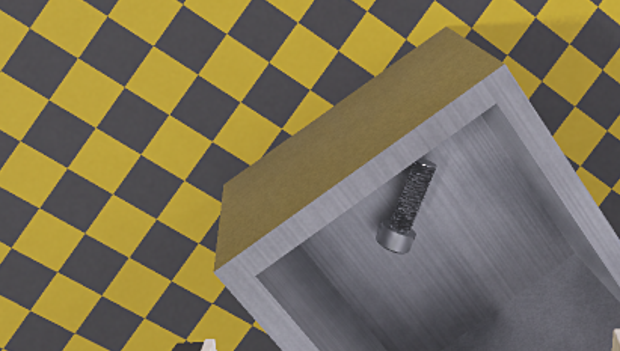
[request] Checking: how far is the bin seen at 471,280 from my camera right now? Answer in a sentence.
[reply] Its depth is about 28.7 centimeters.
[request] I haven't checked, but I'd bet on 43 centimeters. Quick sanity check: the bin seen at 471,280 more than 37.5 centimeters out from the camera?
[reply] Nope
